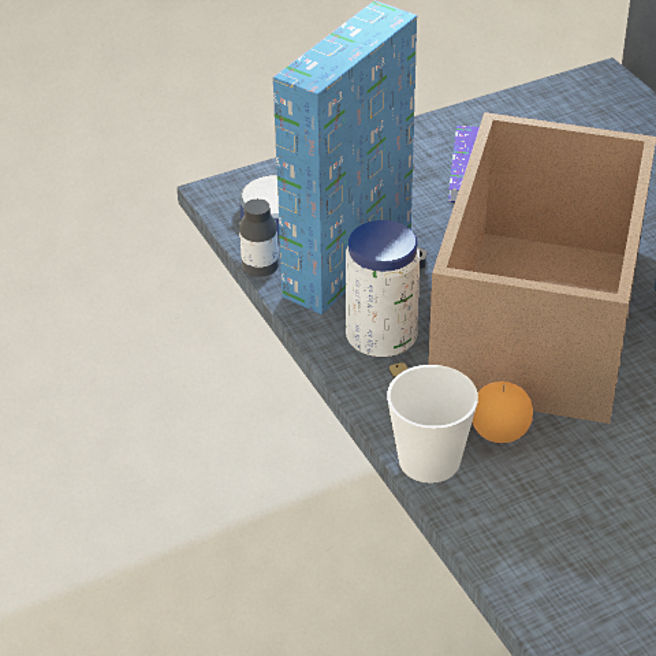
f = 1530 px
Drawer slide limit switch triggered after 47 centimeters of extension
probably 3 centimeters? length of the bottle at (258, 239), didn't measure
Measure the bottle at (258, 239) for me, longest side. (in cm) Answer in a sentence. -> The true length of the bottle at (258, 239), not its pixel size, is 9 centimeters.
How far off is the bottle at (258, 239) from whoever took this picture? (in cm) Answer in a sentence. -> The camera sees the bottle at (258, 239) at a depth of 177 centimeters.
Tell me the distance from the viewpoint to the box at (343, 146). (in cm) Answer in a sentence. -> The distance from the camera to the box at (343, 146) is 165 centimeters.
